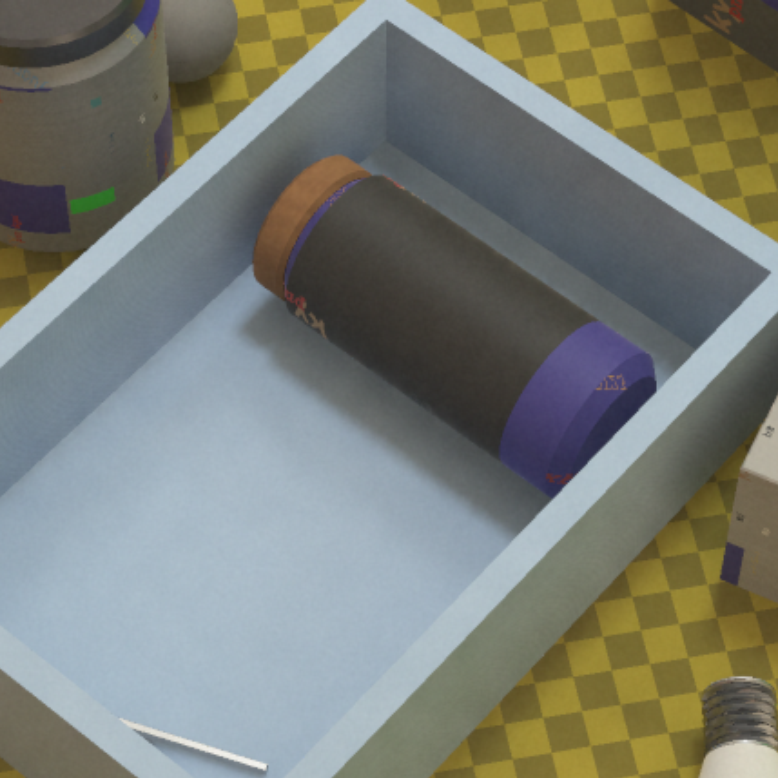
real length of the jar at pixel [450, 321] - 15 centimeters
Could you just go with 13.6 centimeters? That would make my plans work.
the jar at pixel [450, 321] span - 15 centimeters
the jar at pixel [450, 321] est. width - 6 centimeters
